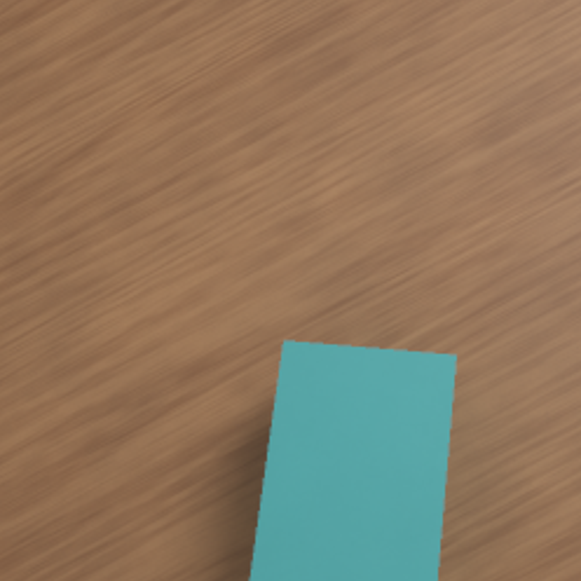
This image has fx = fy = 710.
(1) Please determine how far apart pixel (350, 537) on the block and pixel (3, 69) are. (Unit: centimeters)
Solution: Around 30.9 cm, point to point.
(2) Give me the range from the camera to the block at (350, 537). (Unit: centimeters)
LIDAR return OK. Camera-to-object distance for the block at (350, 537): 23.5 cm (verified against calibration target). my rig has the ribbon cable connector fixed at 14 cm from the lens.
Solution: Depth: 23.5 cm.
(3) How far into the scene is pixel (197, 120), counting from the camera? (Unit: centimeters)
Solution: 36.2 cm.
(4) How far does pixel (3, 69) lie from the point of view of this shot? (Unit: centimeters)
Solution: The depth is 39.5 cm.
